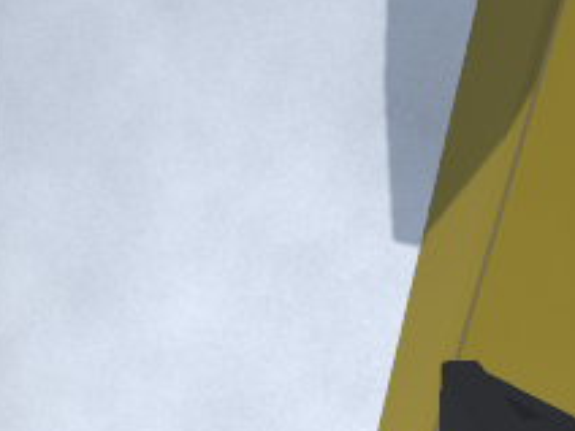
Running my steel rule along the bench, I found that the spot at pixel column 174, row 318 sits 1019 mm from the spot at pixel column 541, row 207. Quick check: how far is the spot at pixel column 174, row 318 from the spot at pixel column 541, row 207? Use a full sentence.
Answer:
The spot at pixel column 174, row 318 and the spot at pixel column 541, row 207 are 1019 mm apart.
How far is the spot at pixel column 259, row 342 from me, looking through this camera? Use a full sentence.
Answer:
The distance between the lens and the spot at pixel column 259, row 342 is 229 mm.
